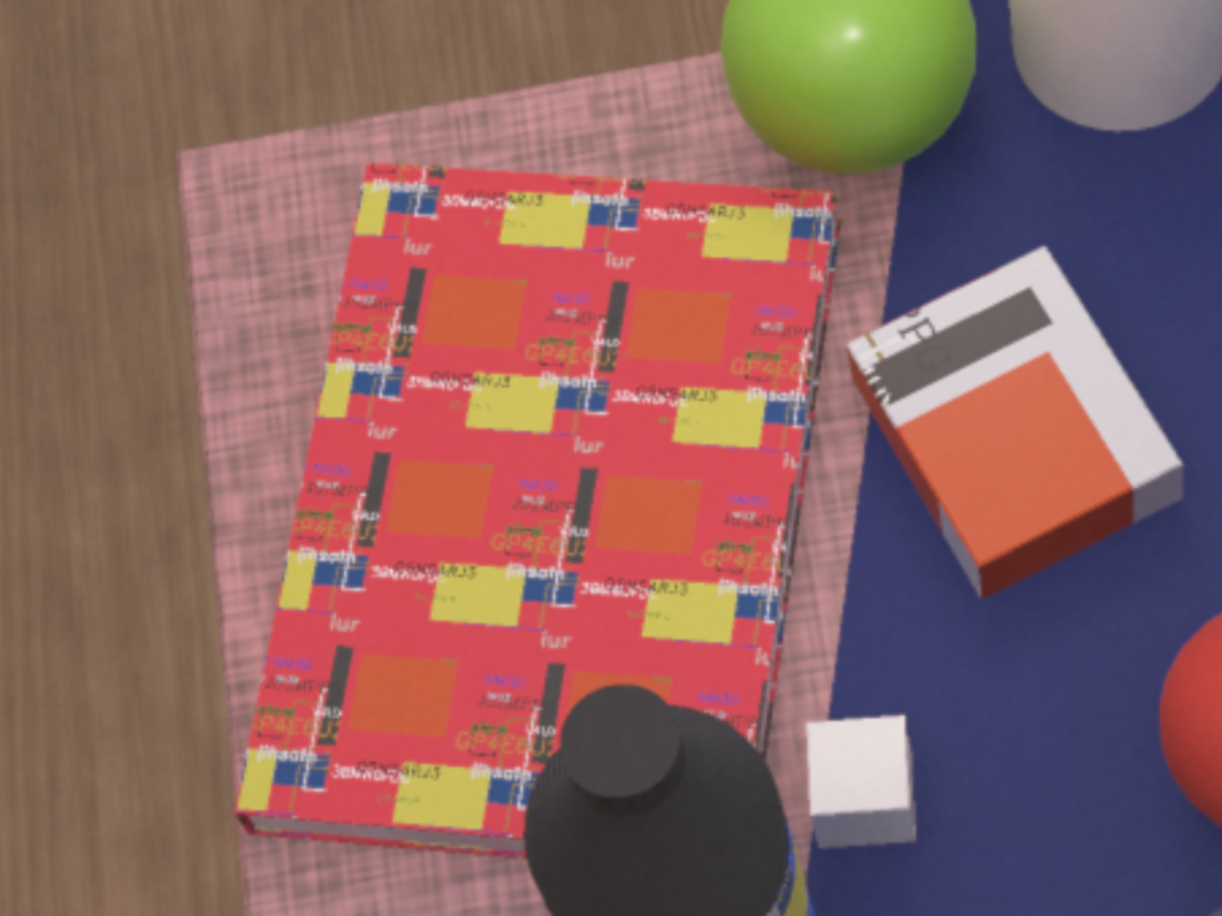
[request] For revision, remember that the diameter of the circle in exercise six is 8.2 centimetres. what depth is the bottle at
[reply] 88.4 centimetres.
